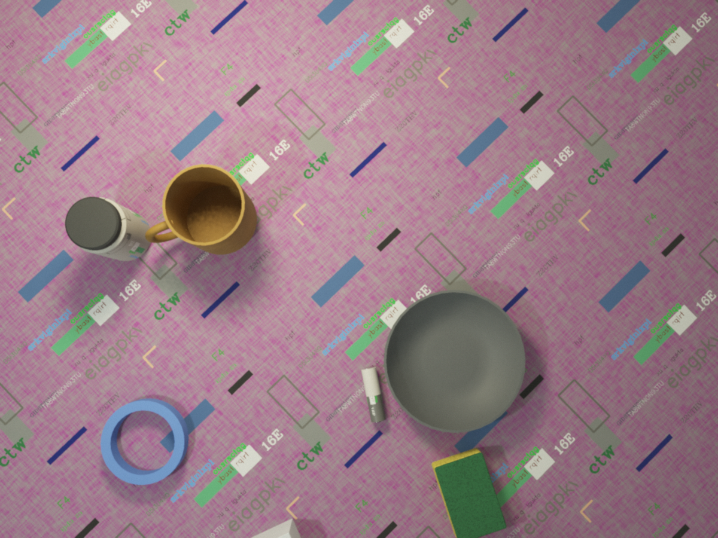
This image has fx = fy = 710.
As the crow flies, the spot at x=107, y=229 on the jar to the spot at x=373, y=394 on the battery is 362 millimeters.
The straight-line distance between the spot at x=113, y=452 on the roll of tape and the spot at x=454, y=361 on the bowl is 426 millimeters.
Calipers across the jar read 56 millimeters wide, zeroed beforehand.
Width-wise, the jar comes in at 56 millimeters.
